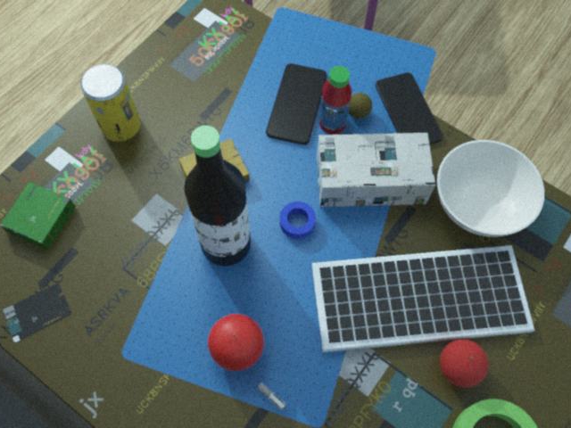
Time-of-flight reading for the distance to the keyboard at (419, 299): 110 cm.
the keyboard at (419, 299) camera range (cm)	110
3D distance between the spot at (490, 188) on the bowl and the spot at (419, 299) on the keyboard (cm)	27.8
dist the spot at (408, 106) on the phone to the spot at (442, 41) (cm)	141.3
